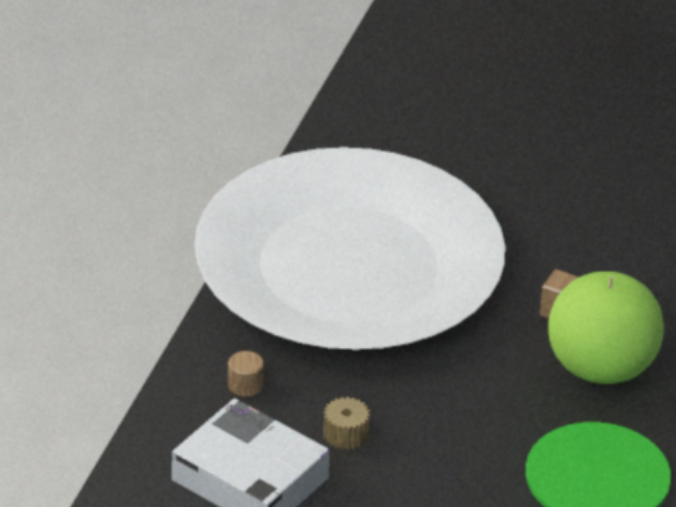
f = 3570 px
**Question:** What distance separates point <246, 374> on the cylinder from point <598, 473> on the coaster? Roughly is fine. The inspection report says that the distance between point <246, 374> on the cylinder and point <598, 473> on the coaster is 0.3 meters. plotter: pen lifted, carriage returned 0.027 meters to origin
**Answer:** Straight line: 0.3 meters.

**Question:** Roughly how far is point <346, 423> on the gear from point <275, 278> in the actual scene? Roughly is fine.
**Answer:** I get 0.2 meters.

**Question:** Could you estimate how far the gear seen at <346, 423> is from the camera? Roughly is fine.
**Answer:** 2.9 meters.

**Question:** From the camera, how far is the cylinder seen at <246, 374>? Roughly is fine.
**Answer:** That's 2.9 meters.

